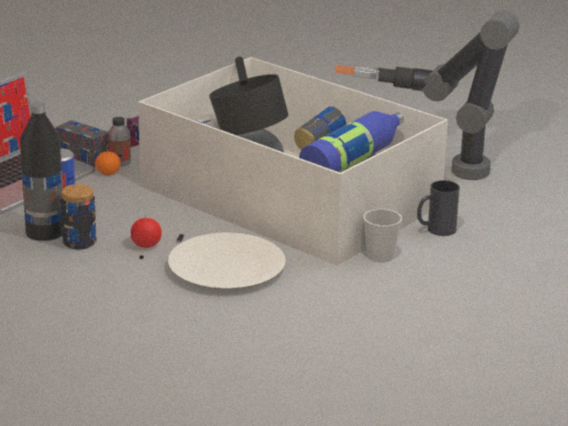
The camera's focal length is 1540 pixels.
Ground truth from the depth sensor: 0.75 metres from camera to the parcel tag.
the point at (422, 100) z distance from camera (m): 4.22
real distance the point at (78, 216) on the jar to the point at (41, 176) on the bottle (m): 0.12
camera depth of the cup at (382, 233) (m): 3.33
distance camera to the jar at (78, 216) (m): 3.36
